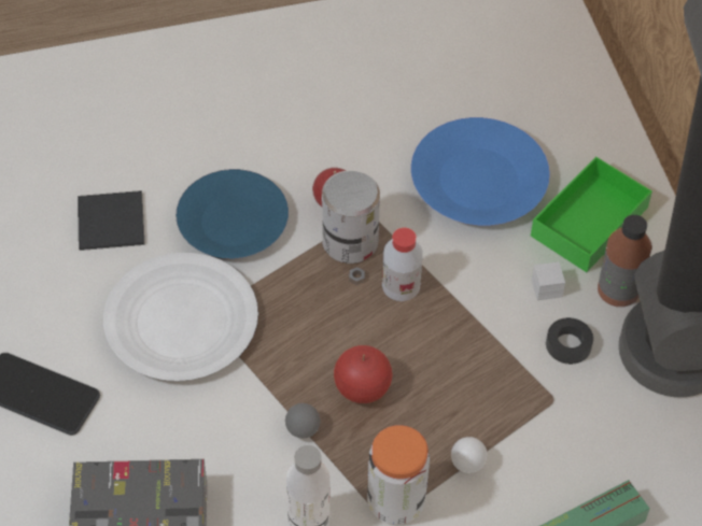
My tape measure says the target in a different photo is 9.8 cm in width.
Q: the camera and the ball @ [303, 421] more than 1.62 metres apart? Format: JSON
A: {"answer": true}
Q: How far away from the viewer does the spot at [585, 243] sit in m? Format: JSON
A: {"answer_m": 2.16}
